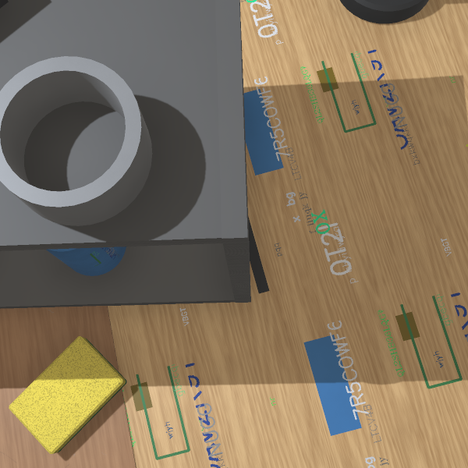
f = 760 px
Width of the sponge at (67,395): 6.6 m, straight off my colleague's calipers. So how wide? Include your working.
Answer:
6.6 m can't be right, so I'll go by the picture.
Distance ≈ 74.1 cm
Edges: (43, 371), (90, 418)
Span in the image = √((90 − 43)² + (418 − 371)²) = 66 px
True span = distance × span in the image ÷ focal length = 74.1 × 66 ÷ 760 = 6.4 cm
